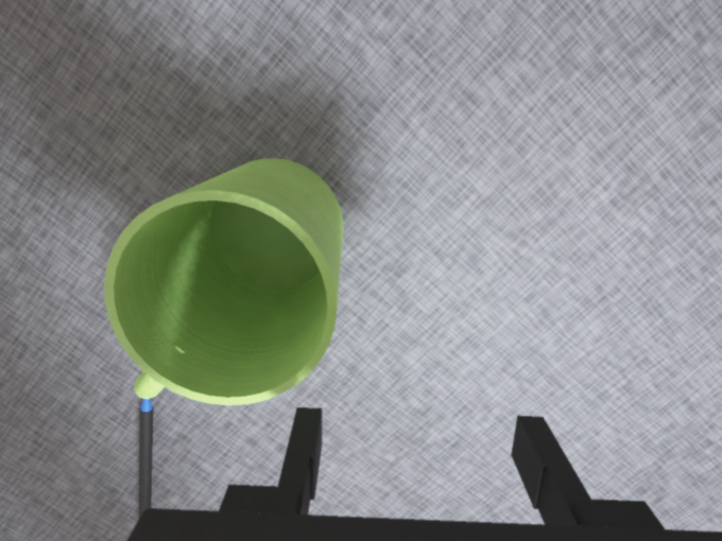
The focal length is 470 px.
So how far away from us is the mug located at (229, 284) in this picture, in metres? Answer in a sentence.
It's 0.244 meters away.
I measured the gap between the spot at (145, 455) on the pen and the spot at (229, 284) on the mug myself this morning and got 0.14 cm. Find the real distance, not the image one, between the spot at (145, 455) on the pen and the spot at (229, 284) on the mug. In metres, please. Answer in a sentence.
0.14 cm can't be right. It looks like about 0.137 meters.
